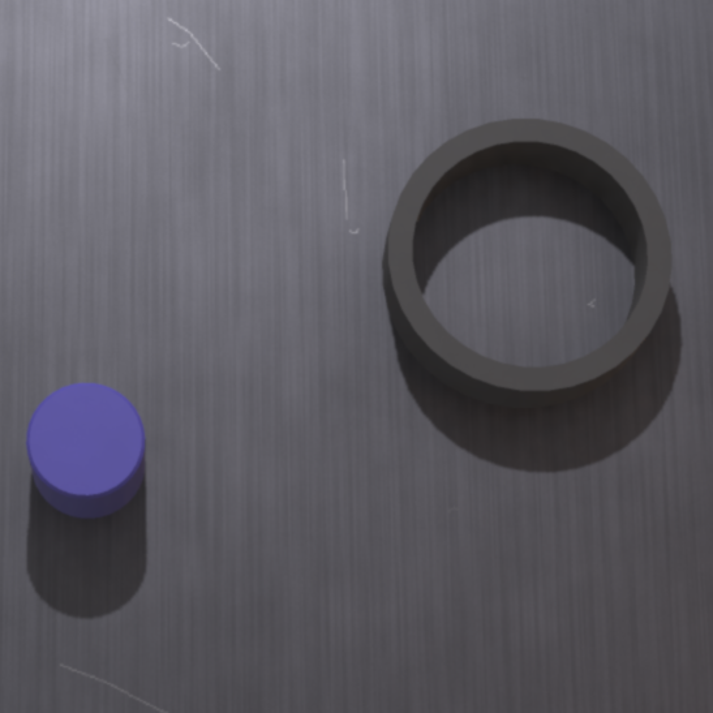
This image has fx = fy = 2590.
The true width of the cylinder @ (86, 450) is 0.036 m.
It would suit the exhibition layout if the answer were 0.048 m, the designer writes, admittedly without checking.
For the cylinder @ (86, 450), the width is 0.036 m.
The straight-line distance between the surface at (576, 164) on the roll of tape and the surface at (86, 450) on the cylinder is 0.19 m.
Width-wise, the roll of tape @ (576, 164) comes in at 0.091 m.
